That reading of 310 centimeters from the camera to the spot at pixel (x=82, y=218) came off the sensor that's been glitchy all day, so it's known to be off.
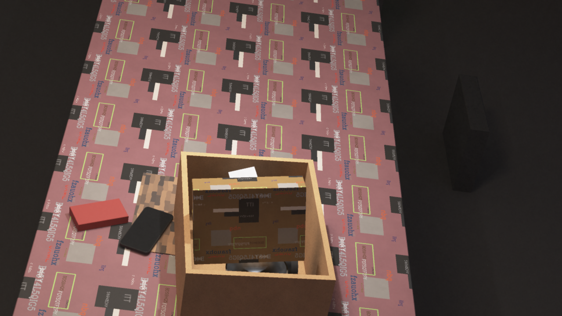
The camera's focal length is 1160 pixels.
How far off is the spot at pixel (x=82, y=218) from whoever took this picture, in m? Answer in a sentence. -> The camera is separated from the spot at pixel (x=82, y=218) by 2.59 metres.
